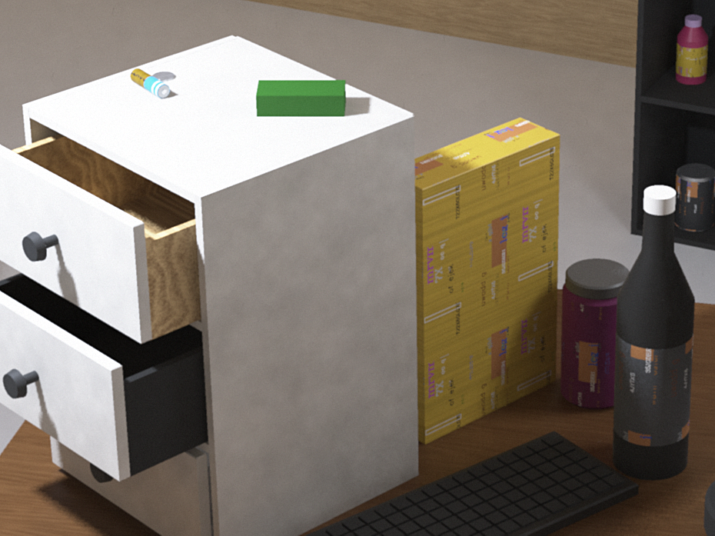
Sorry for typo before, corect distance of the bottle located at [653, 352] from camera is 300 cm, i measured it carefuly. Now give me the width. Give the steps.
Distance from the camera ≈ 300.0 cm (from the question)
Edges: (616, 331), (692, 334)
Size in pixels = √((692 - 616)² + (334 - 331)²) = 76 px
Focal length ≈ 2450 px
Physical size = distance from the camera · size in pixels / focal length = 300.0 · 76 / 2450 = 9.3 cm
